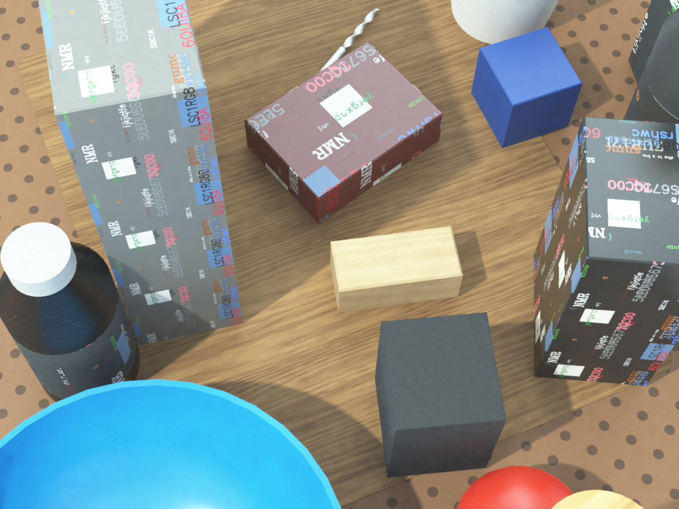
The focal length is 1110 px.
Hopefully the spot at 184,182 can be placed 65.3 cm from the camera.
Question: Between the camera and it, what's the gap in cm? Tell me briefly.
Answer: About 46.7cm from the camera.

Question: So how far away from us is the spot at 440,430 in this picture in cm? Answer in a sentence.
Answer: That's 50.5cm.

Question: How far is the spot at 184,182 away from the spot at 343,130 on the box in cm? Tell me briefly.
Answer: Estimated: 17.9cm.

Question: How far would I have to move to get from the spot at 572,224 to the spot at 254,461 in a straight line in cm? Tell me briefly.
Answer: Looks like 18.7cm.

